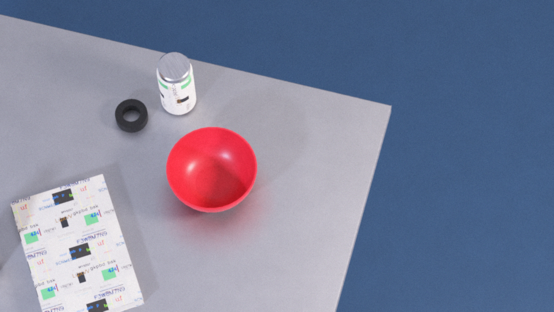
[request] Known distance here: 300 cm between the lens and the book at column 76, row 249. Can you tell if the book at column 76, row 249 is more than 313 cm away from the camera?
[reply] No.
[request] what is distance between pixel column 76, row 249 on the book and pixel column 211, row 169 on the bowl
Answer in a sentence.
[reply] The 3D distance between pixel column 76, row 249 on the book and pixel column 211, row 169 on the bowl comes to 25 cm.
